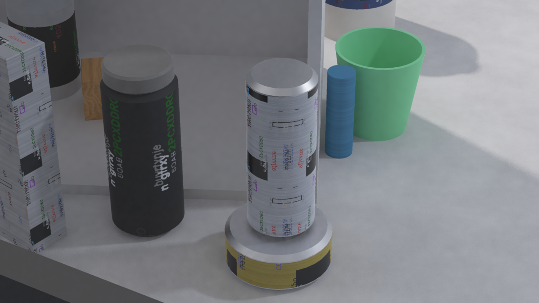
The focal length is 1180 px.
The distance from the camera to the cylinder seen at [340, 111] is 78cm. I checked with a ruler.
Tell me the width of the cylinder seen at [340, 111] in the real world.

2cm.

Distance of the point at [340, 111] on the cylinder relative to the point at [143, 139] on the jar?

16cm.

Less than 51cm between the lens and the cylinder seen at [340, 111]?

No.

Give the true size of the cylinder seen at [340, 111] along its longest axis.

7cm.

